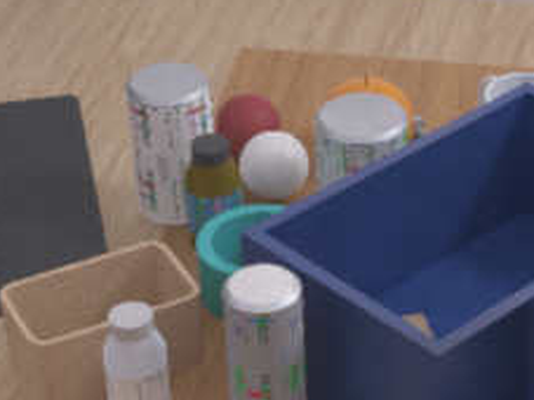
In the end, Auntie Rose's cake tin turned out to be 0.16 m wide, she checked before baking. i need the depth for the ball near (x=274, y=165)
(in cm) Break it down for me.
Real span ~ 5.4 cm
Endpoints: (241, 165), (306, 165)
Span in pixels = 306 - 241 = 65 px
Focal length ~ 1990 px
Distance = focal length * real span / span in pixels = 1990 * 5.4 / 65 = 165.3 cm
